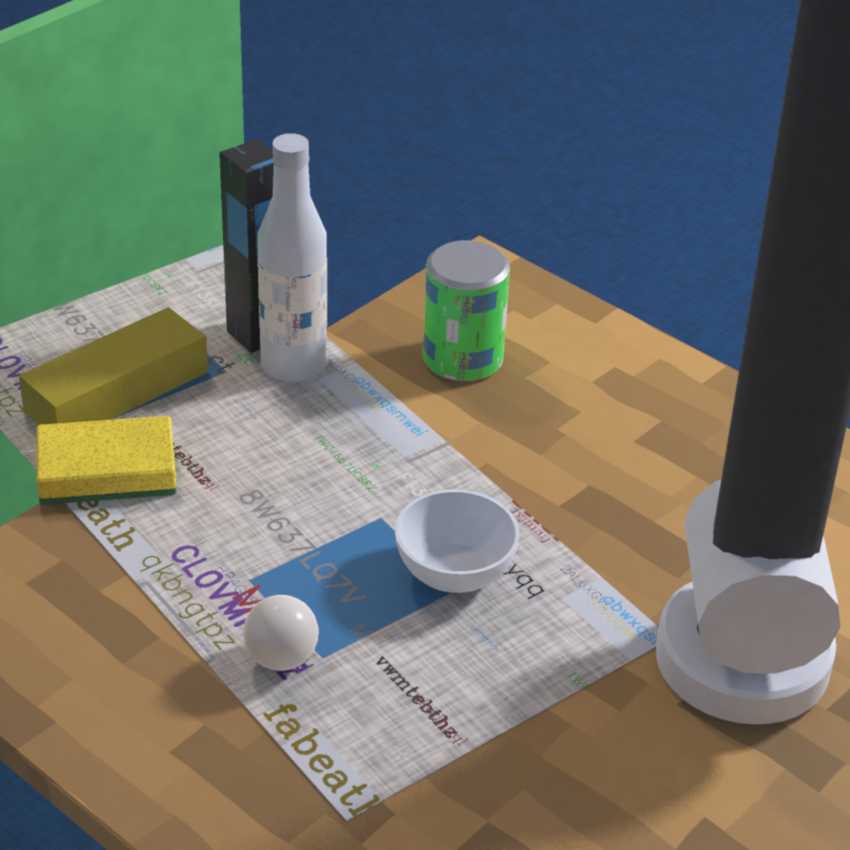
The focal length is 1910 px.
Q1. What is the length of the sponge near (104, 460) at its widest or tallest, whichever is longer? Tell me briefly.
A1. Approximately 0.4 ft.

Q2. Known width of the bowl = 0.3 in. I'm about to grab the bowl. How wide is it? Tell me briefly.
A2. Roughly 0.3 ft. The 0.3 in figure must have the wrong number or unit.

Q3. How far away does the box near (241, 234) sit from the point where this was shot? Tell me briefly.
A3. The camera is 5.5 ft from the box near (241, 234).

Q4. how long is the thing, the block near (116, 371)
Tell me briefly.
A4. 0.6 ft, roughly.

